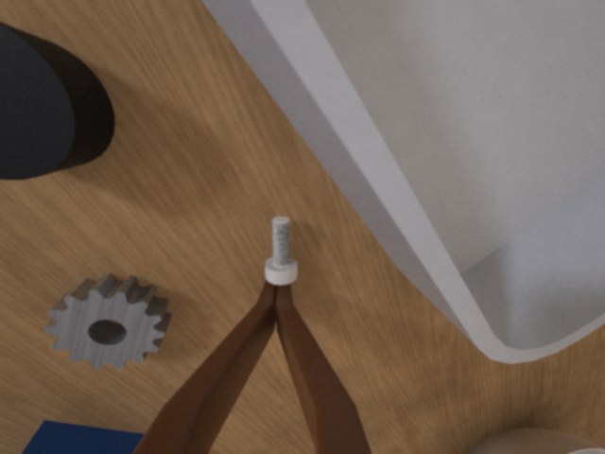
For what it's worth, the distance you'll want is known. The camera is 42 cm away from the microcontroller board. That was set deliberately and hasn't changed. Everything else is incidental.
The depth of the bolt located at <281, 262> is 11.3 cm.
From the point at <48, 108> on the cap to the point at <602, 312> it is 20.6 cm.
